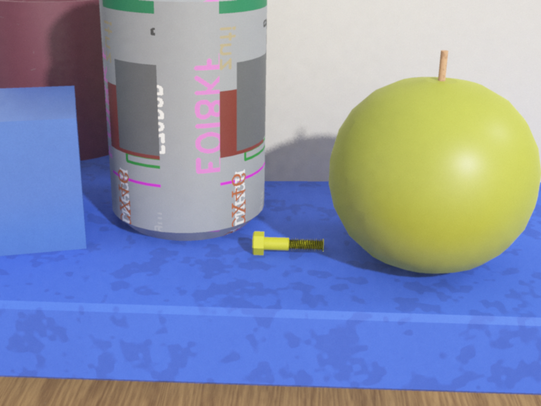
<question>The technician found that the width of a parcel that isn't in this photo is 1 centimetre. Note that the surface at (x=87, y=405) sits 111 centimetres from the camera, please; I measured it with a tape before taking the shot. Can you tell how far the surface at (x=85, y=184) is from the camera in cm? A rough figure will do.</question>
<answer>26 centimetres</answer>
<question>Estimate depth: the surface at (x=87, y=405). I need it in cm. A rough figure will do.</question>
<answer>111 centimetres</answer>
